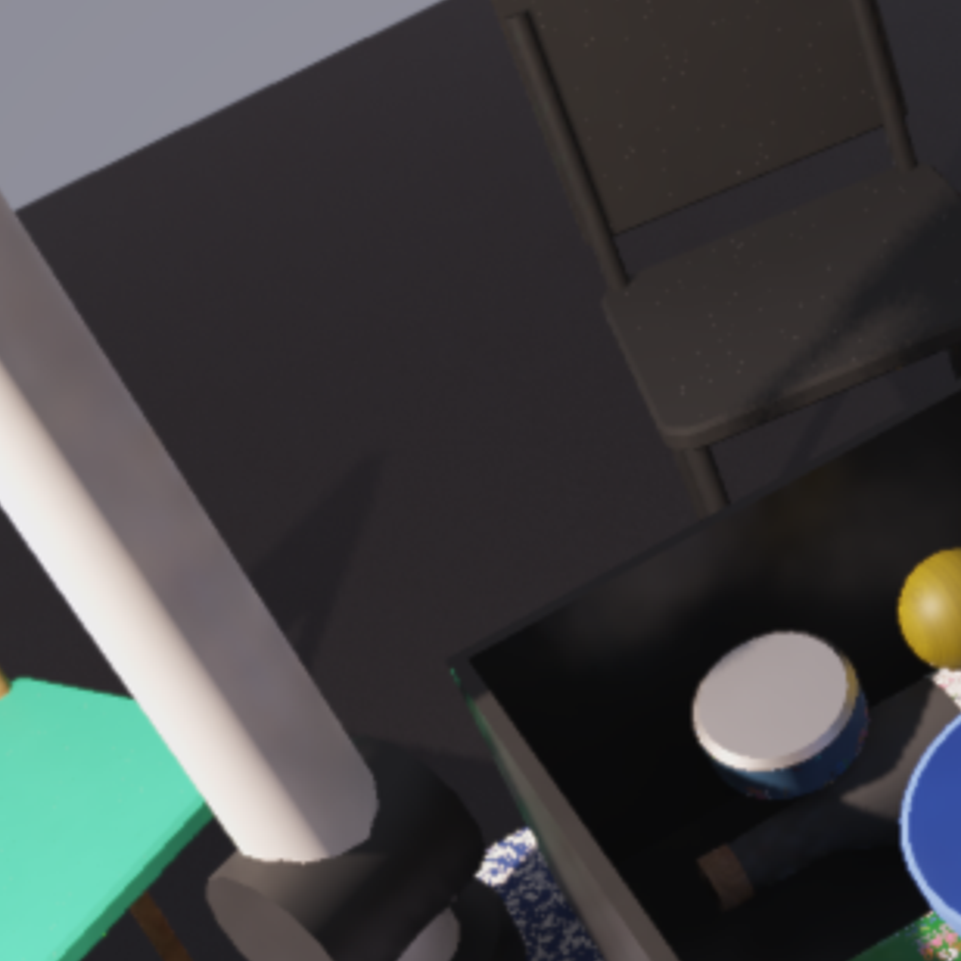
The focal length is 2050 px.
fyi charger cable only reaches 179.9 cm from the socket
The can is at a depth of 101.9 cm.
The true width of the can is 8.4 cm.
